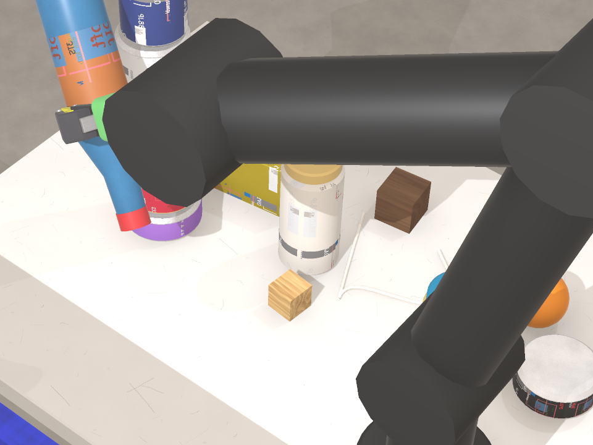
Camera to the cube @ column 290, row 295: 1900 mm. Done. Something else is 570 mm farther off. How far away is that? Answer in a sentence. That would be 2470 mm.
